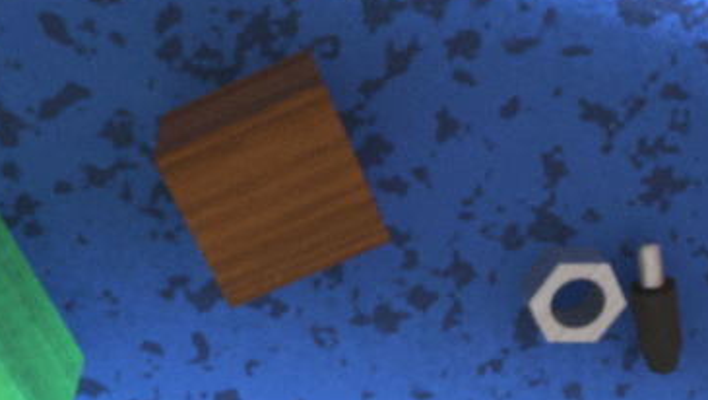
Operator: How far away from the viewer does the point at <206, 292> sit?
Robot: about 9 inches
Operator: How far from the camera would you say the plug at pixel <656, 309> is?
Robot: about 9 inches
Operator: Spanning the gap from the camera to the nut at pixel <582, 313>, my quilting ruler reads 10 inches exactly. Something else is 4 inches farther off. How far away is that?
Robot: 14 inches
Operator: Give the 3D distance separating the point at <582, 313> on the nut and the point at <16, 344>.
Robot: about 5 inches
